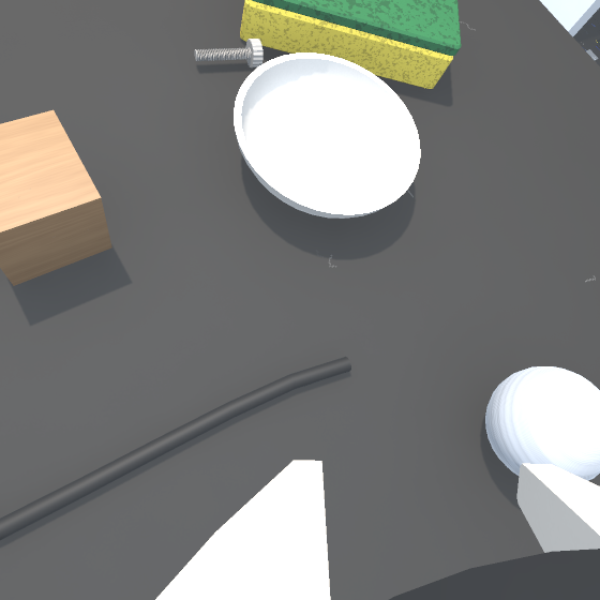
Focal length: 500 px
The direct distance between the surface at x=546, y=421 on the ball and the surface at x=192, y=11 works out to 0.234m.
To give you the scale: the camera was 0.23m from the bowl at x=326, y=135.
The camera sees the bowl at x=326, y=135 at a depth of 0.23m.
